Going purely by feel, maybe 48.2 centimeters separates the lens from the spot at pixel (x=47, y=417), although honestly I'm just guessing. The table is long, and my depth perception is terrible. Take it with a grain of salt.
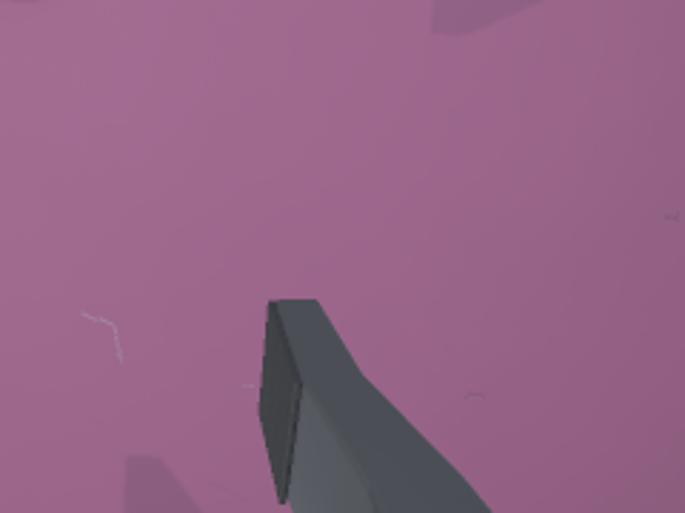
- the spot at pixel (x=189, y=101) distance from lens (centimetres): 18
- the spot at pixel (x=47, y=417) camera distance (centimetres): 20.4
